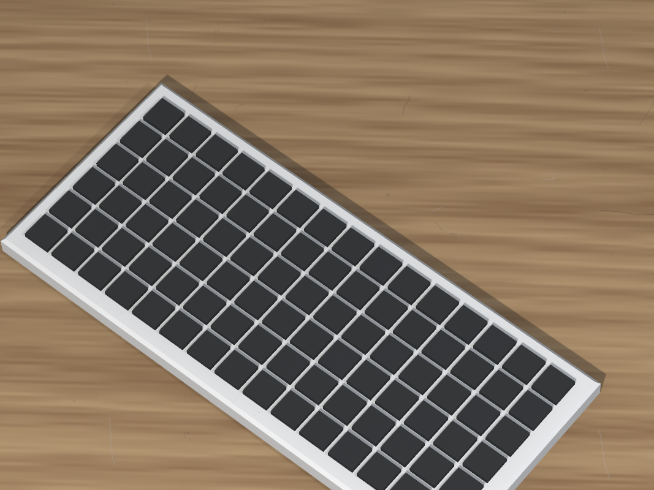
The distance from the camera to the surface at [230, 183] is 1.7 m.
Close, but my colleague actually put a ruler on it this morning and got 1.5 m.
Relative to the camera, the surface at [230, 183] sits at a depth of 1.5 m.
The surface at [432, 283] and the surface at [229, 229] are 0.1 m apart.
